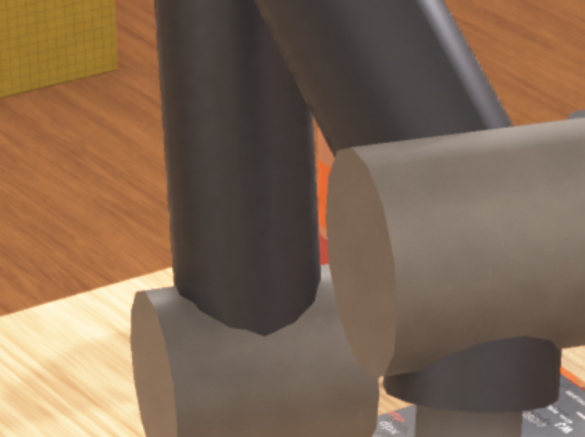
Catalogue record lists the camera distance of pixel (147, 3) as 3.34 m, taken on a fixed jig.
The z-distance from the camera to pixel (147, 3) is 3.34 m.
